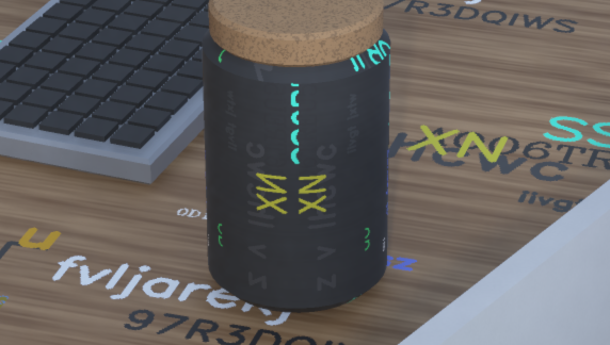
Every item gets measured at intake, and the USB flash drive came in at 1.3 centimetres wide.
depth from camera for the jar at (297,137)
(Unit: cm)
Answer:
Estimated at 96.4 centimetres.
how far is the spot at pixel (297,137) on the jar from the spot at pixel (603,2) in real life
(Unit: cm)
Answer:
About 38 centimetres.
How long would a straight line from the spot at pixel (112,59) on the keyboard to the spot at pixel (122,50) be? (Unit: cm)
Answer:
About 1.1 centimetres, straight-line.
